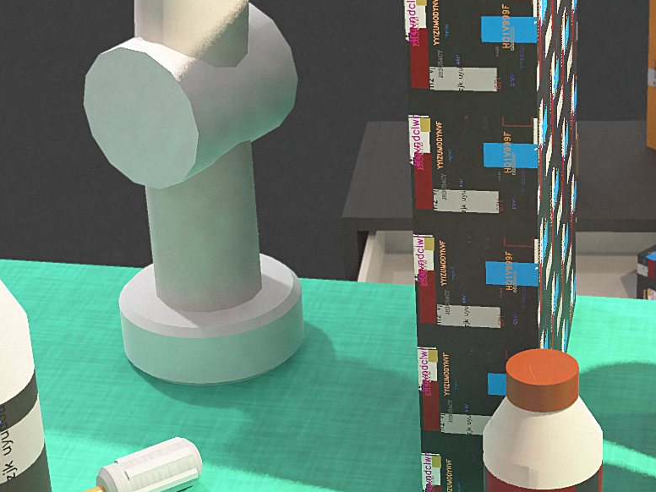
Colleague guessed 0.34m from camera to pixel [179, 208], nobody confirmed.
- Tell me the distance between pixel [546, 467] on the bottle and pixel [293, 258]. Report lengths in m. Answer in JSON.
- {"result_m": 2.36}
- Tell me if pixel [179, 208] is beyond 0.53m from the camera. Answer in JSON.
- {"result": true}
